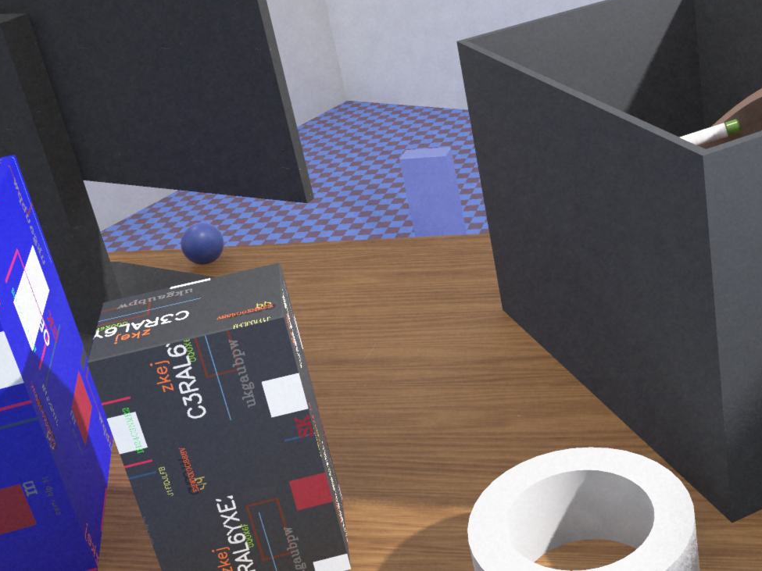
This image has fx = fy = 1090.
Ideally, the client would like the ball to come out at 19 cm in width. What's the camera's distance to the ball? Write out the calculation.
True size ≈ 3.8 cm
Edges: (187, 258), (216, 229)
Apparent size = √((216 - 187)² + (258 - 229)²) = 41 px
Distance from the camera = focal length × true size / apparent size = 1090 × 3.8 / 41 = 101.0 cm
